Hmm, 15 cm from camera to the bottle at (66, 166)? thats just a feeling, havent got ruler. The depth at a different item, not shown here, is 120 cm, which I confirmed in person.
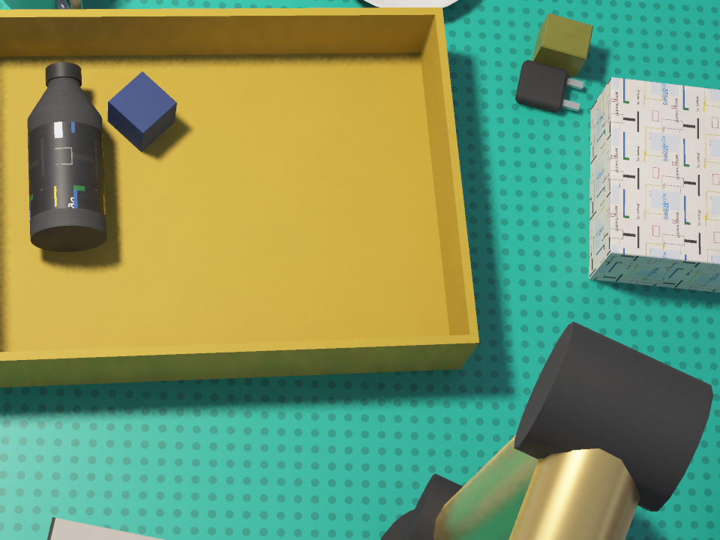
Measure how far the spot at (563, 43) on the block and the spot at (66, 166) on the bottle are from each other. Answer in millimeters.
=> 452
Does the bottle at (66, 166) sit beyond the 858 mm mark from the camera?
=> yes
